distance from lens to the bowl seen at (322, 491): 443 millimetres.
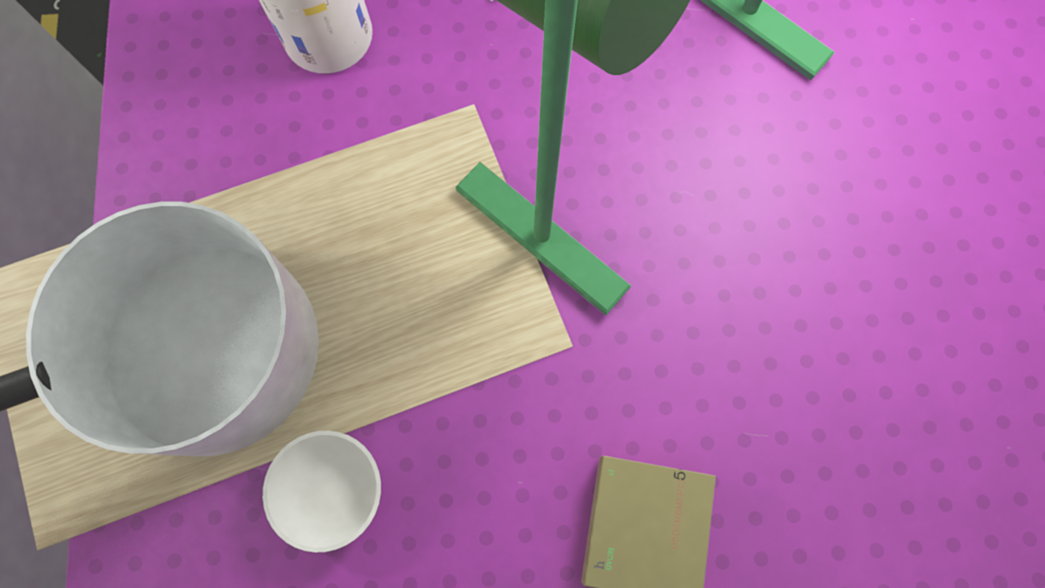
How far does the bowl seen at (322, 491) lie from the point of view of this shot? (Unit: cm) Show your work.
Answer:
Distance from the camera ≈ 44.3 cm, as given
So the depth is 44.3 cm.
